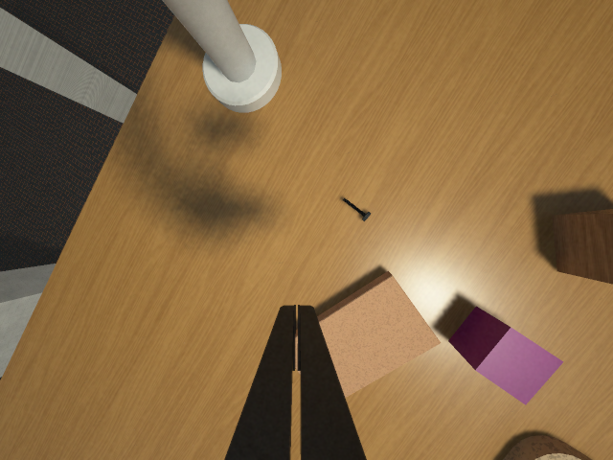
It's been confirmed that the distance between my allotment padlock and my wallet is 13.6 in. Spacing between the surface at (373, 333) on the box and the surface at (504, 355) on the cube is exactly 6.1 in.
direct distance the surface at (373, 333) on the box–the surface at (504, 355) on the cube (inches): 6.1
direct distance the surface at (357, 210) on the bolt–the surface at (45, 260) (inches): 107.9
